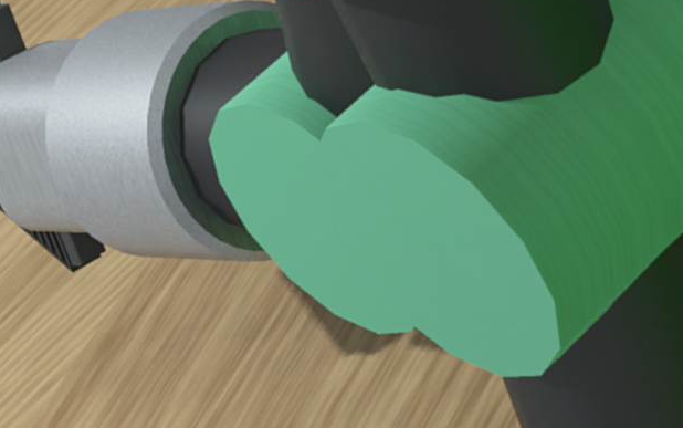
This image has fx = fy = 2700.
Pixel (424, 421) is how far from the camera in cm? Approx. 87.5 centimetres
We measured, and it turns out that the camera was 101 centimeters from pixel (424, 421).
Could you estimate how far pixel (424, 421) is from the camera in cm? 101 centimetres
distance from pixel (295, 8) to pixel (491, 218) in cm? Approx. 9.1 centimetres
